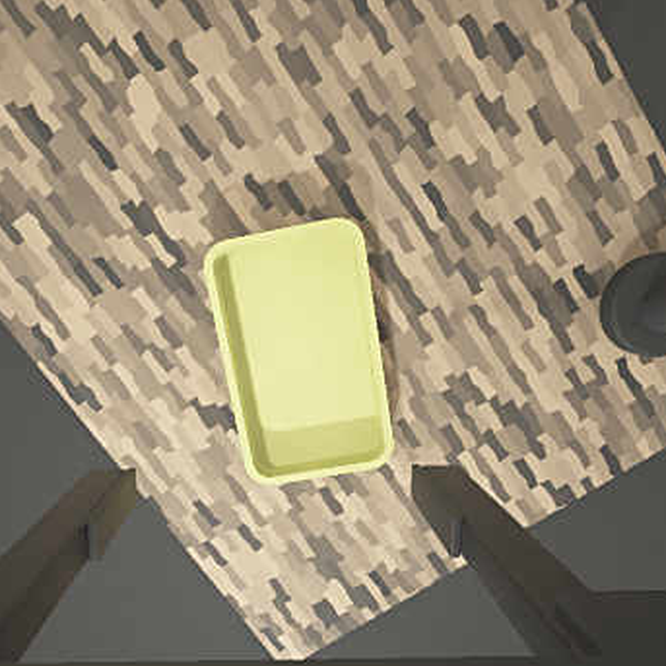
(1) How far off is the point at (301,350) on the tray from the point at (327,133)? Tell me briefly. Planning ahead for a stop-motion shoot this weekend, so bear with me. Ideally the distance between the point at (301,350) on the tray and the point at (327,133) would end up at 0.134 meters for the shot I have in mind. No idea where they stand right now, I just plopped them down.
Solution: Approximately 0.188 meters.
